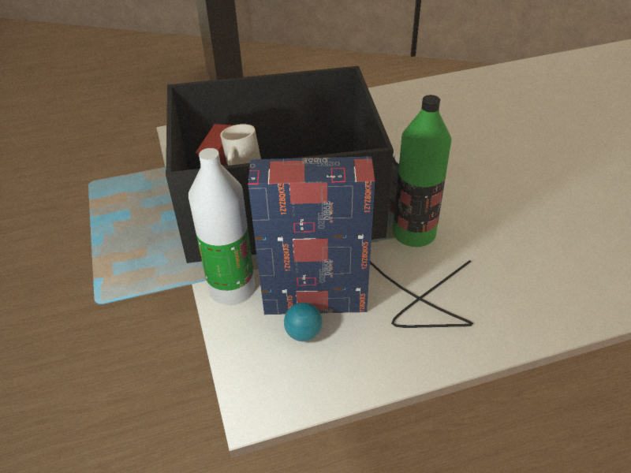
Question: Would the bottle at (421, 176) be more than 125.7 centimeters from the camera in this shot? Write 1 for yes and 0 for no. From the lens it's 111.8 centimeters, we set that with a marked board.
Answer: 0

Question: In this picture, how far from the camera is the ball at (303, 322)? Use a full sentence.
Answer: The camera is separated from the ball at (303, 322) by 104.4 centimeters.

